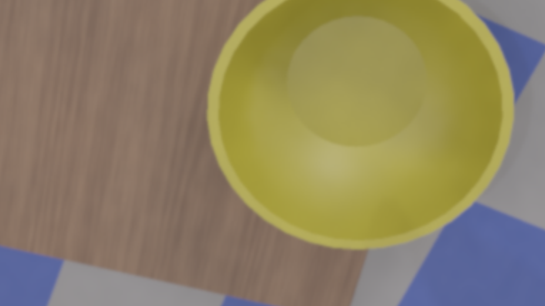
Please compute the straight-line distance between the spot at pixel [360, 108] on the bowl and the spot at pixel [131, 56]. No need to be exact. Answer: around 7 cm
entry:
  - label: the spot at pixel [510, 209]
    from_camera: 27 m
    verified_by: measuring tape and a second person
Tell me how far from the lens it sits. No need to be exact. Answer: I think there's been a mix-up: it looks like 27 cm, not 27 m.
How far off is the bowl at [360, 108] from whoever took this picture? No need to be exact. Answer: around 25 cm
